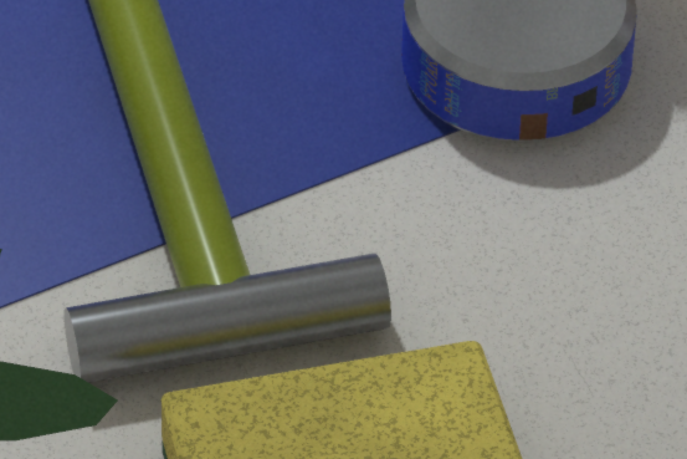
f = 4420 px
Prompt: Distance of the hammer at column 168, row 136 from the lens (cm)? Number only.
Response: 157

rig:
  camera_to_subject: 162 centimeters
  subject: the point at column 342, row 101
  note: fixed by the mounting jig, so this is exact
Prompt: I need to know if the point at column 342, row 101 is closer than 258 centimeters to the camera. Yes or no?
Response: yes

